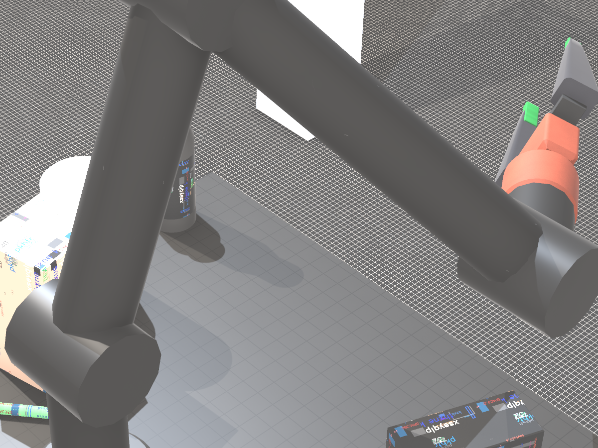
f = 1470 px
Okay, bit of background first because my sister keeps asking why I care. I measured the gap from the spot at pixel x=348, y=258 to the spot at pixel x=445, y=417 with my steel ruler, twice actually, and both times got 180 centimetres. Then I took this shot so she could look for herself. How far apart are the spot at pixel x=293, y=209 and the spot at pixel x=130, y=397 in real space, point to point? 187.1 centimetres
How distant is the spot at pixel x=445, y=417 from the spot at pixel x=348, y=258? 180 centimetres
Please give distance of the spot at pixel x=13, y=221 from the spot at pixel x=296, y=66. 32.1 centimetres
